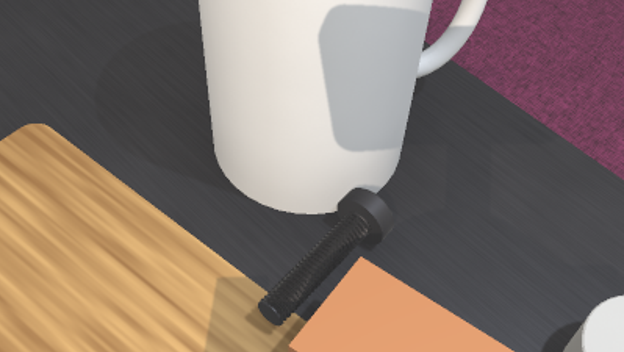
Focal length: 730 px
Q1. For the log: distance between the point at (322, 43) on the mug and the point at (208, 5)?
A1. Approx. 4.2 centimeters

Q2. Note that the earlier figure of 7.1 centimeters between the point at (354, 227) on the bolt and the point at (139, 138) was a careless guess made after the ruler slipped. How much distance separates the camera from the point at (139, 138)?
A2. Approx. 32.5 centimeters

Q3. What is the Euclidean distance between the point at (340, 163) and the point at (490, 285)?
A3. Approx. 7.7 centimeters

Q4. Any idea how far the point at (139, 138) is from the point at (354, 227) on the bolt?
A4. Approx. 10.7 centimeters

